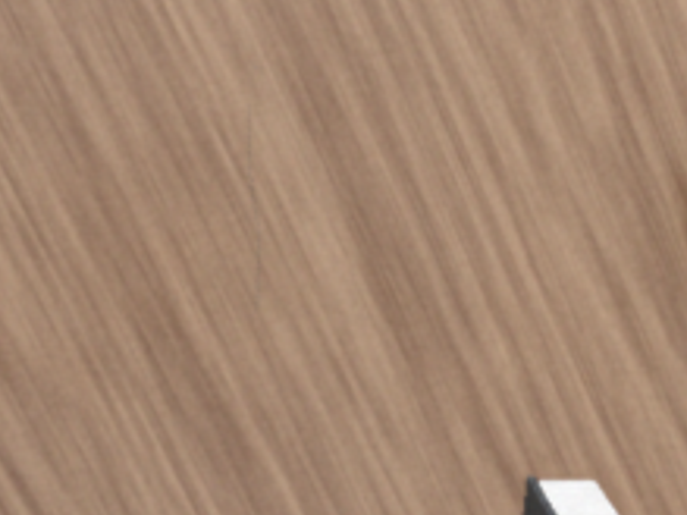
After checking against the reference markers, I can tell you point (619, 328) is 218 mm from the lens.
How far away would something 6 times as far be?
That comes to 1308 mm.

